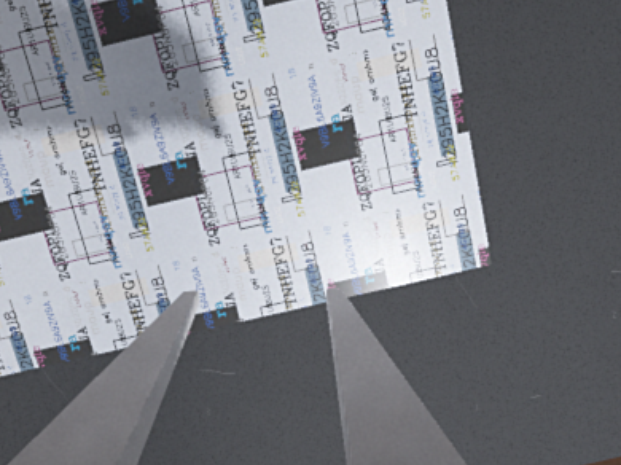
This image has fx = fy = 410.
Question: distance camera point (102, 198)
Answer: 20.7 centimetres

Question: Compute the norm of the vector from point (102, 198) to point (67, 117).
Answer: 4.4 centimetres

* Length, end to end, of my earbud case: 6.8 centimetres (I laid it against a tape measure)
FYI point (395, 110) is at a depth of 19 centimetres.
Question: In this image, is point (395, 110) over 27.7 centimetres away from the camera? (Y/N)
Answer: N

